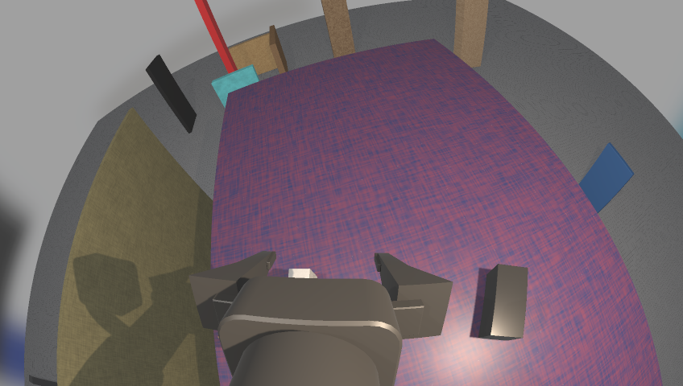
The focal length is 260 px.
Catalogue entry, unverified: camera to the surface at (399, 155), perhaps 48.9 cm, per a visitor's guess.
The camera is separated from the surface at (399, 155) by 47.7 cm.
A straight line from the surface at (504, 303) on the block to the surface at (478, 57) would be 263.6 cm long.
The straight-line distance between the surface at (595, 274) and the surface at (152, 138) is 124.9 cm.
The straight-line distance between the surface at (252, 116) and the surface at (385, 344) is 66.6 cm.
